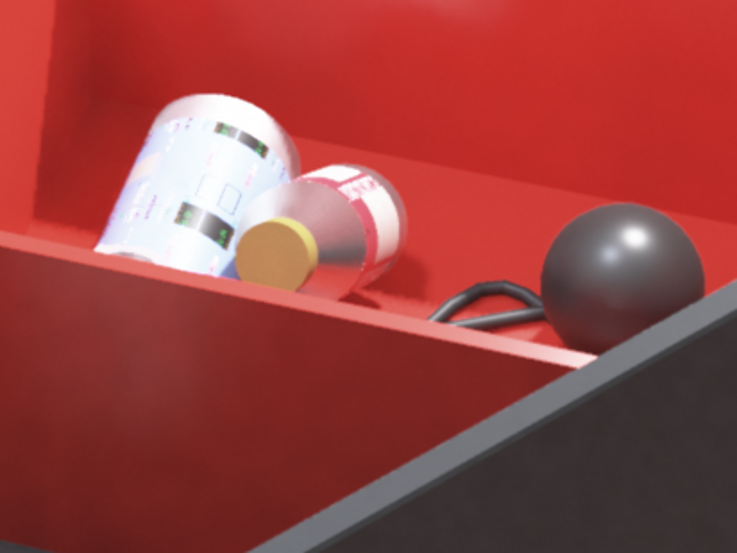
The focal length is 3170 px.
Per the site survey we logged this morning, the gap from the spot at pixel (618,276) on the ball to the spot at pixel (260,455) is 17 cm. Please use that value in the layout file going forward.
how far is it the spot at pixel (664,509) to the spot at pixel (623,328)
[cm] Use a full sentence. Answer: Between the spot at pixel (664,509) and the spot at pixel (623,328), the distance is 54.3 cm.
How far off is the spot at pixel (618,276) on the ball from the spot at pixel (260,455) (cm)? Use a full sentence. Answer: The Euclidean distance from the spot at pixel (618,276) on the ball to the spot at pixel (260,455) measures 17 cm.
